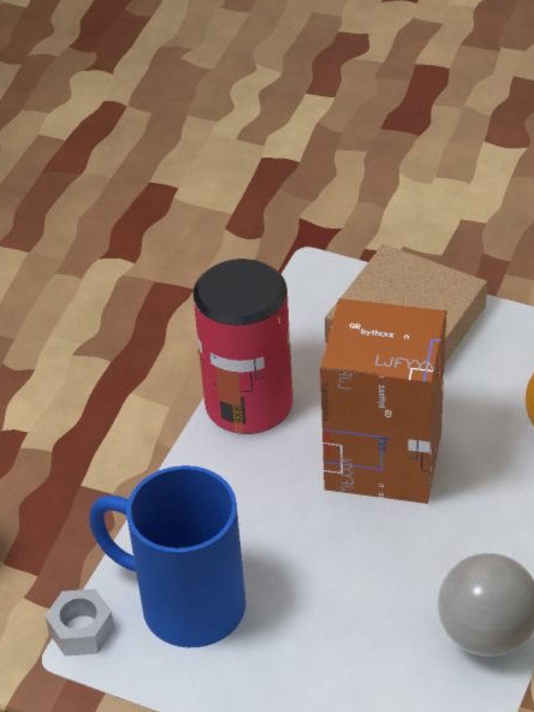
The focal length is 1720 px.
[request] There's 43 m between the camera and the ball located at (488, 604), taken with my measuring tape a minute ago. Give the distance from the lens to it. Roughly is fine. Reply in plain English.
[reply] I think there's been a mix-up: it looks like 43 inches, not 43 m.
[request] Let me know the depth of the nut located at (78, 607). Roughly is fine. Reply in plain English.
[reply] The nut located at (78, 607) sits about 46 inches away.
